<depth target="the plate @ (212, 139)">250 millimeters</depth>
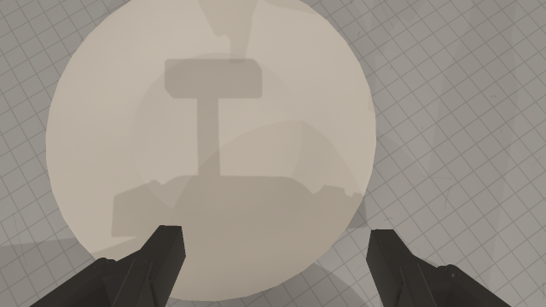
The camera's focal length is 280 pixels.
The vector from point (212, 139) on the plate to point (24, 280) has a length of 197 millimeters.
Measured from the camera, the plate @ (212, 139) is 250 millimeters away.
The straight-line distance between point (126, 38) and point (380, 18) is 235 millimeters.
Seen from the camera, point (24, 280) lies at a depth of 238 millimeters.
